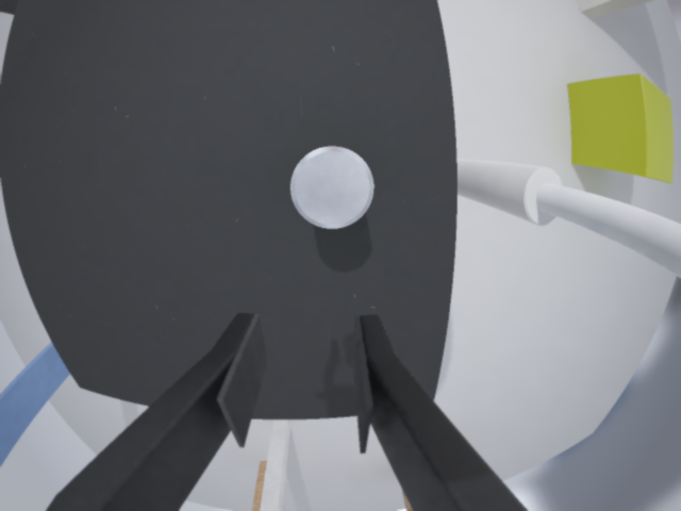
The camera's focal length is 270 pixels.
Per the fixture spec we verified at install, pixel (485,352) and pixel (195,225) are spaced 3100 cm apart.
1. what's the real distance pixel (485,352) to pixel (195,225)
3100 cm can't be right. It looks like about 176.7 cm.
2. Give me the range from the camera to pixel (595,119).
81.2 cm
